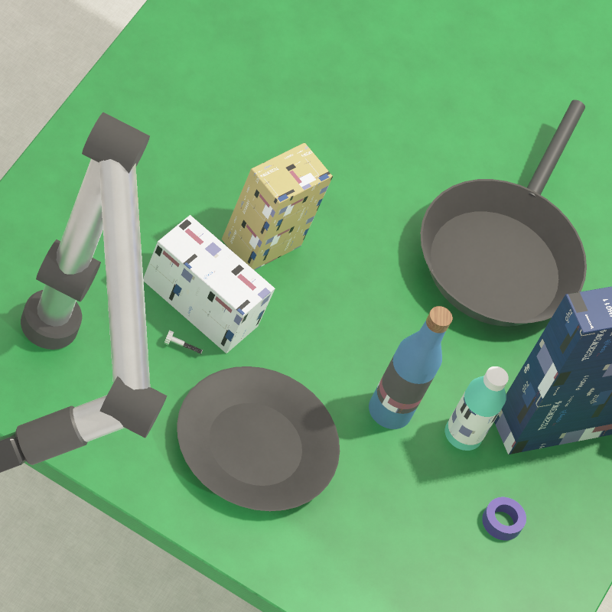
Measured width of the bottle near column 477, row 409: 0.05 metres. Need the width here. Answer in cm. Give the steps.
Physical span ≈ 5.0 cm (given)
There's nothing to calculate: the width is 5.0 cm.
